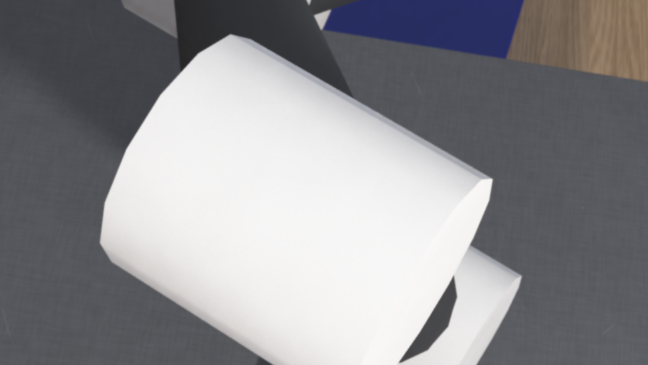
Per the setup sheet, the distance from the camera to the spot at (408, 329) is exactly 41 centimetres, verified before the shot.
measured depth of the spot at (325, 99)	39 centimetres
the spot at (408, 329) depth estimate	41 centimetres
